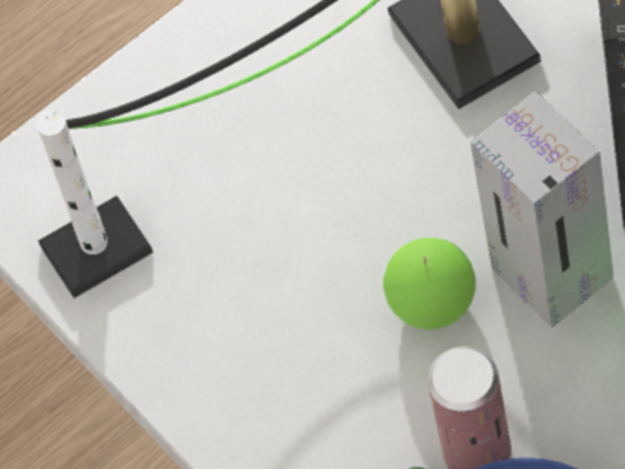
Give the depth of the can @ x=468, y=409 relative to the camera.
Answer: 9.1 feet.
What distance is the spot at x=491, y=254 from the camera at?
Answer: 9.7 feet.
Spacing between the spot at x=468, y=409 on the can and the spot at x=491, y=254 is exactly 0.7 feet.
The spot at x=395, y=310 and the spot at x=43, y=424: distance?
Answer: 3.6 feet.
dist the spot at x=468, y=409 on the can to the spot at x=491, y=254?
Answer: 0.7 feet.
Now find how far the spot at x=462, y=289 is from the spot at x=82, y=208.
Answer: 1 foot.
